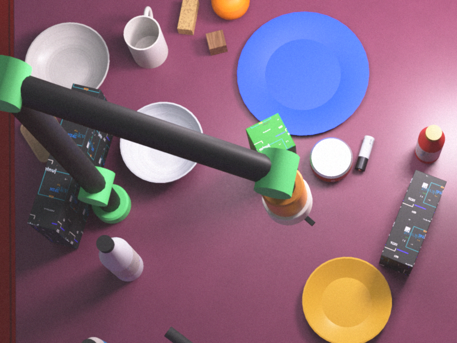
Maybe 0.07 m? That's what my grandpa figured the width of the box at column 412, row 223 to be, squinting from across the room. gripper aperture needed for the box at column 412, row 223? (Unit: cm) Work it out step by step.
Distance from the camera: about 191.9 cm
Opposite edges: (397, 216), (428, 228)
Apparent size = sqrt((428 - 397)^2 + (228 - 216)^2) = 33 px
Focal length: about 1030 px
Actual size = distance from the camera * apparent size / focal length = 191.9 * 33 / 1030 = 6.1 cm
